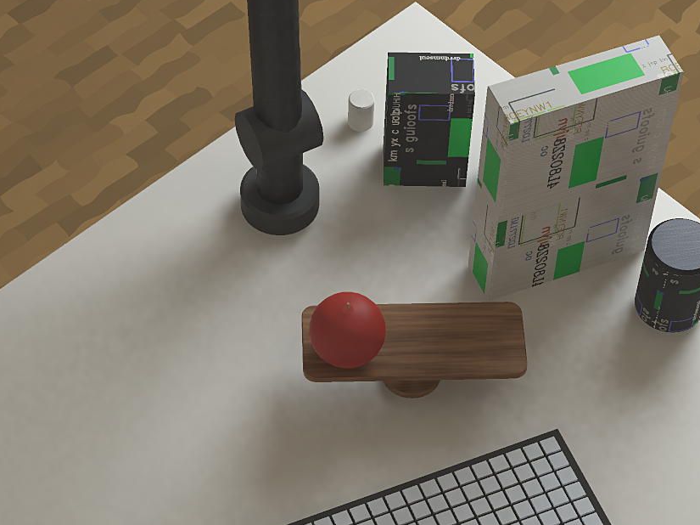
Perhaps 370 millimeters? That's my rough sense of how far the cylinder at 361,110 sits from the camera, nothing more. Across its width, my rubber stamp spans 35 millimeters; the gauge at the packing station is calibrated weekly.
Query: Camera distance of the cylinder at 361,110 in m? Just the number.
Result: 2.33
